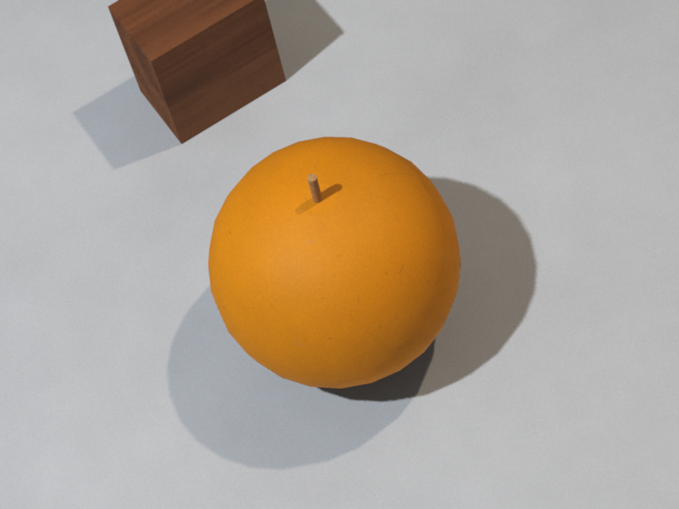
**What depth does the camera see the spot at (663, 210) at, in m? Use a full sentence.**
The camera is separated from the spot at (663, 210) by 0.5 meters.

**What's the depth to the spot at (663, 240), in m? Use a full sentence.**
The spot at (663, 240) has a depth from the camera of 0.5 meters.

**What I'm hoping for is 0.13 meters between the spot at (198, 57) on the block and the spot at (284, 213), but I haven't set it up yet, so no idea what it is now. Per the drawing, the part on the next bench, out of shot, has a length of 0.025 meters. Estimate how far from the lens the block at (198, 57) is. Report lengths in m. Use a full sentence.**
The z-distance from the camera to the block at (198, 57) is 0.52 meters.

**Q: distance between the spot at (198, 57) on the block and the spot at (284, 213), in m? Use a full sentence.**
The 3D distance between the spot at (198, 57) on the block and the spot at (284, 213) comes to 0.09 meters.

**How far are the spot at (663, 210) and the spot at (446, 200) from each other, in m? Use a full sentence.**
The distance from the spot at (663, 210) to the spot at (446, 200) is 0.06 meters.

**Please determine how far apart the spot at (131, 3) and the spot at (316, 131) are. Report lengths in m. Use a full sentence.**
Going straight from the spot at (131, 3) to the spot at (316, 131) covers 0.07 meters.

